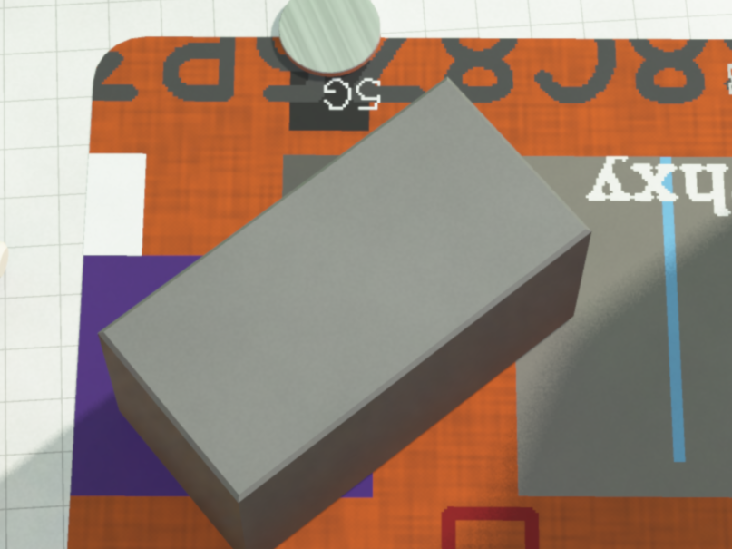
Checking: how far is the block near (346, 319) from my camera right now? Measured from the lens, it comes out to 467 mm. The stated value is 467 mm.
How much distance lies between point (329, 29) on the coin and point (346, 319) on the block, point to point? 98 mm
